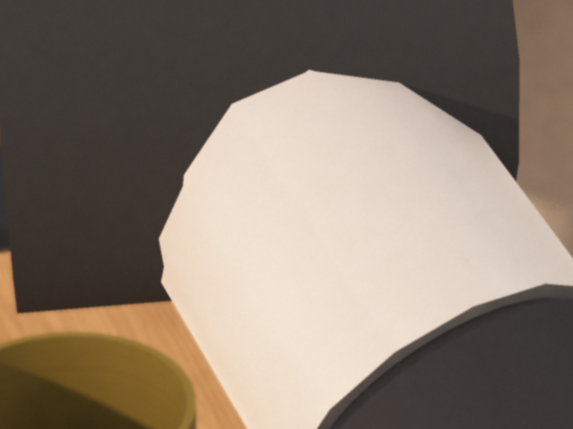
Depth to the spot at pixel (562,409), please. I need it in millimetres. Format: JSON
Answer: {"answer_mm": 229}
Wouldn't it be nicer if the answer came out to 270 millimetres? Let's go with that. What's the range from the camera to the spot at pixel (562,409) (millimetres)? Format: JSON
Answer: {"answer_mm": 229}
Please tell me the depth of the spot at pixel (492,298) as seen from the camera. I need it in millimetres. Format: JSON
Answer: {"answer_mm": 239}
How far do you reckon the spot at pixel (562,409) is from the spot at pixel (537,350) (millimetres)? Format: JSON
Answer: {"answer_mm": 9}
